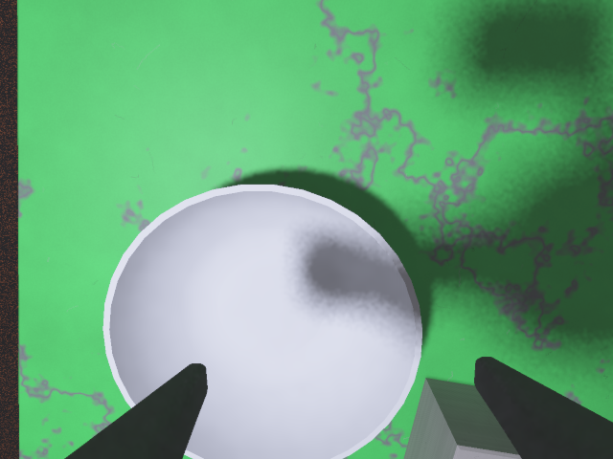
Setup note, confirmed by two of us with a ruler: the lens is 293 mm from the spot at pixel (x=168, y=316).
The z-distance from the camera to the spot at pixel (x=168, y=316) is 293 mm.
